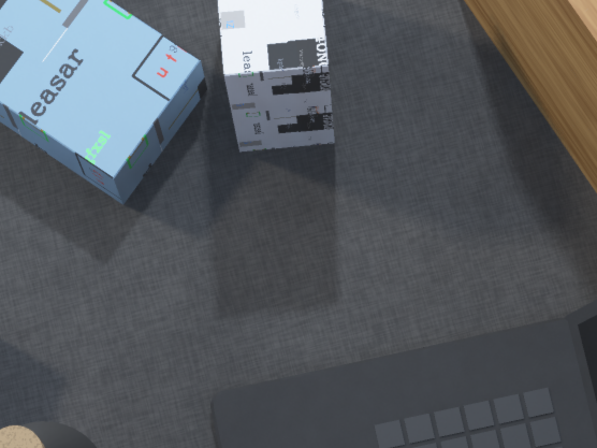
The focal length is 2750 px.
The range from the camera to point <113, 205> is 1.77 m.
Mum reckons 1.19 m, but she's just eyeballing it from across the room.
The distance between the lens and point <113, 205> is 1.77 m.
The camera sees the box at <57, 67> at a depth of 1.73 m.
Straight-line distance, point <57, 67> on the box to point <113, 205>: 0.1 m.
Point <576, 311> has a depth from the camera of 1.72 m.
